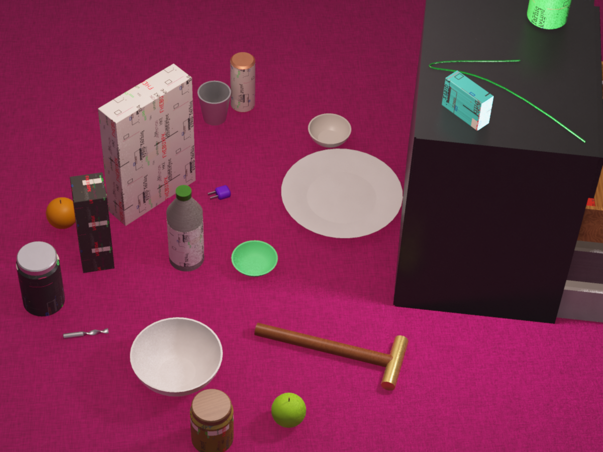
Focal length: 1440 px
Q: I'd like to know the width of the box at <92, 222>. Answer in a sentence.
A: Width-wise, the box at <92, 222> comes in at 0.06 meters.
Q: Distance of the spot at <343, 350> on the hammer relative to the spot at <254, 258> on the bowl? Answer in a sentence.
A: The 3D distance between the spot at <254, 258> on the bowl and the spot at <343, 350> on the hammer comes to 0.29 meters.
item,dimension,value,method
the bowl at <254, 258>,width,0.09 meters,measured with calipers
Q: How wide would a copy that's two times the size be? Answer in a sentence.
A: Going by the figure you gave, it's 0.18 meters.
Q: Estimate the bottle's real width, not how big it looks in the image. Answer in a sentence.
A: The width of the bottle is 0.07 meters.
